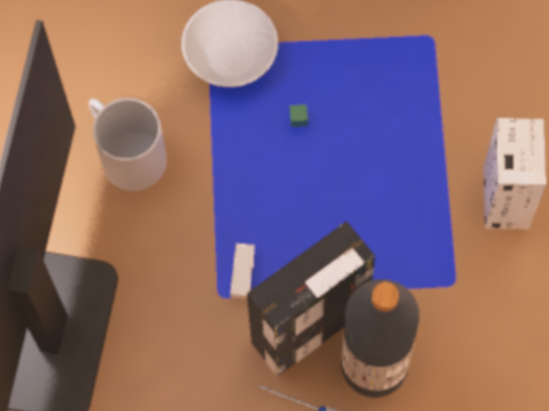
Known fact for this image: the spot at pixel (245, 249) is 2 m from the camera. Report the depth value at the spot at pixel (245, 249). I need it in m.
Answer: 2 m, as you mentioned.
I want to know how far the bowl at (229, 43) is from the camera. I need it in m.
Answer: Depth: 2.1 m.
